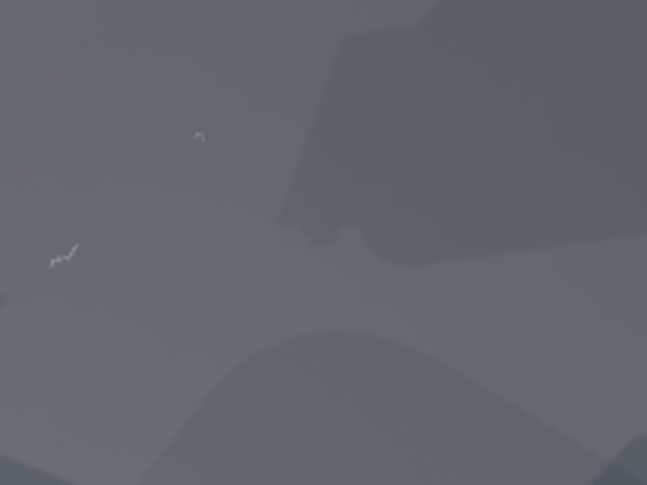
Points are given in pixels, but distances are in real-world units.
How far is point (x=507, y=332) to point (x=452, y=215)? around 3 cm
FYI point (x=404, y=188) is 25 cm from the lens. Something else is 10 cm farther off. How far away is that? 35 cm
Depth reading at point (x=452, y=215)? around 24.8 cm
